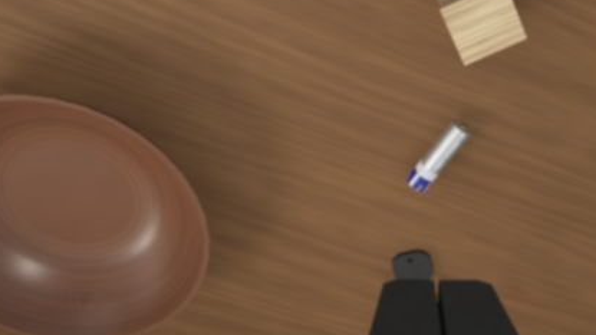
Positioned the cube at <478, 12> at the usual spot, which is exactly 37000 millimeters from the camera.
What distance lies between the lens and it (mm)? It looks closer to 396 millimeters, so I'd double-check that 37000 millimeters.
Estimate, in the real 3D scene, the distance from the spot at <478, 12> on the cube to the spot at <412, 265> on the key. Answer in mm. Approximately 201 millimeters.
